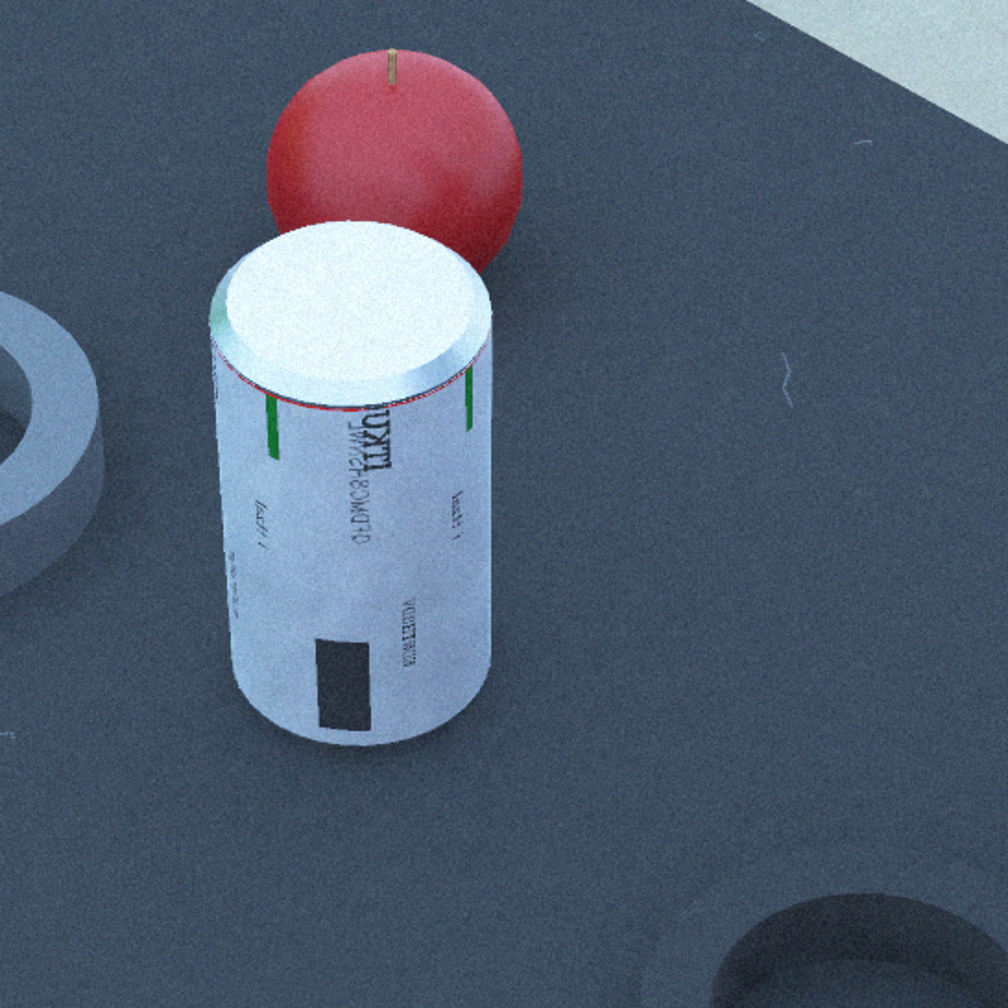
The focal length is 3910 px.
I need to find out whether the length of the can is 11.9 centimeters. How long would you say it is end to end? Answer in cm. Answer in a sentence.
I'd put the can at 13.2 cm.
